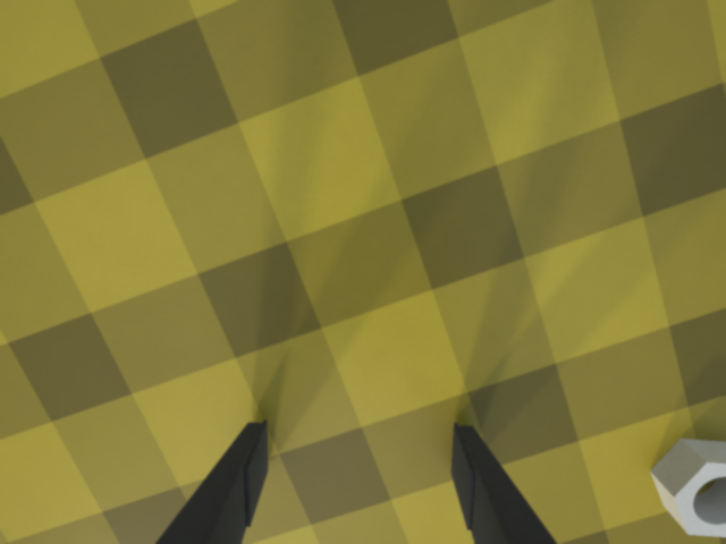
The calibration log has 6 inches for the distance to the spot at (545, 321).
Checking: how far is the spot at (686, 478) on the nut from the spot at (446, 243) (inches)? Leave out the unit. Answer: 4
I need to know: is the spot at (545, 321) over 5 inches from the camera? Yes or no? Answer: yes
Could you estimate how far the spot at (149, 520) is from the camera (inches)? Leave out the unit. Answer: 7
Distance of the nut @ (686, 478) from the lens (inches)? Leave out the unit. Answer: 6
